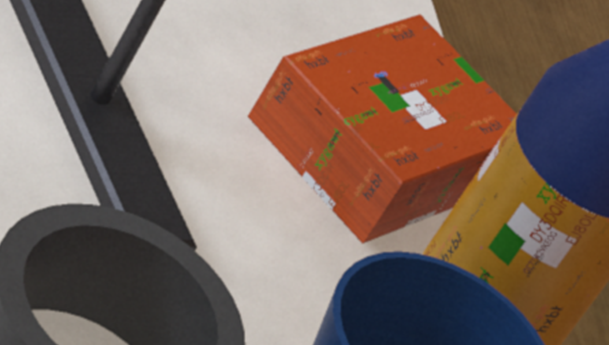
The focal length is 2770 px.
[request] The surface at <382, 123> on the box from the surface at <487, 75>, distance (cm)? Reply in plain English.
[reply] 168.2 centimeters or so.
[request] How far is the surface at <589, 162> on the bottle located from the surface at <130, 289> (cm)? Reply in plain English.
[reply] About 17.8 centimeters, straight-line.
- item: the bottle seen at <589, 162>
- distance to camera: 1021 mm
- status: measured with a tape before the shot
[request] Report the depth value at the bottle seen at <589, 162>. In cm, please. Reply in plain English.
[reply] The depth is 102.1 centimeters.
